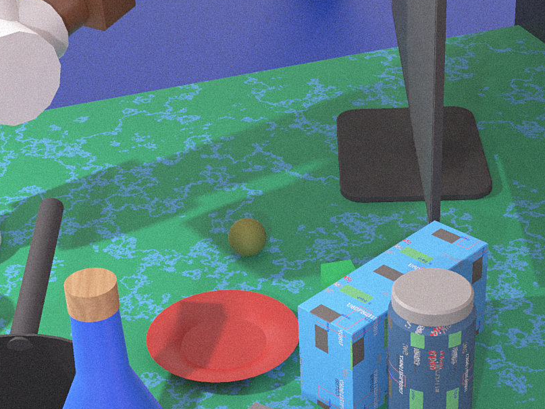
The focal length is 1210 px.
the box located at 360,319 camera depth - 992 millimeters.
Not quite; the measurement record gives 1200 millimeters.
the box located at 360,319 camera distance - 1200 millimeters.
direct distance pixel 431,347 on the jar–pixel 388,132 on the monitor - 678 millimeters.
